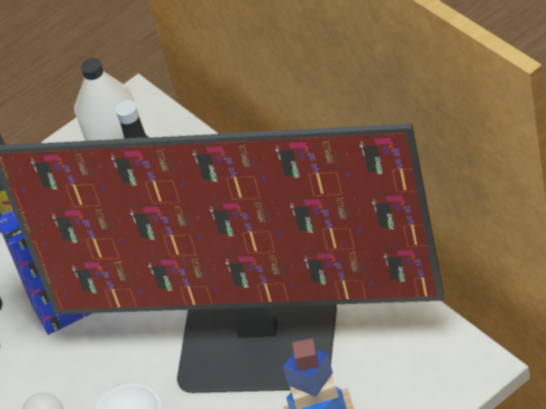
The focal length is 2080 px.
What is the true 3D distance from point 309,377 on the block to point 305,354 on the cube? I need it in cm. Estimated: 3 cm.
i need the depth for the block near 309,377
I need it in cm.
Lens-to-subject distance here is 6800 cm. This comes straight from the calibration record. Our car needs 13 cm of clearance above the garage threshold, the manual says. 6800 cm can't be right. It looks like about 271 cm.
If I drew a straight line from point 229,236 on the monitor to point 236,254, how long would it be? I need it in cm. The distance is about 4 cm.
